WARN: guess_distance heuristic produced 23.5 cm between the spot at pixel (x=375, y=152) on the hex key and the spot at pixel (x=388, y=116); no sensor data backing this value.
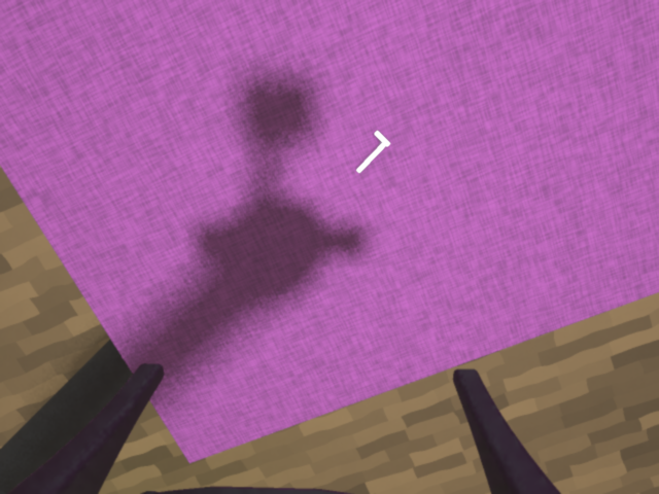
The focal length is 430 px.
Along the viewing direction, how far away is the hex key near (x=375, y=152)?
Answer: I'd estimate 37 cm.
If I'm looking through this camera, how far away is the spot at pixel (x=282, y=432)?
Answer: It's about 123.9 cm away.
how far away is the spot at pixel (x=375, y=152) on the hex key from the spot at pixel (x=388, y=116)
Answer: Looks like 3.2 cm.
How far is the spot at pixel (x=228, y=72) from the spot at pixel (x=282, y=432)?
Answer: It's about 111.3 cm.
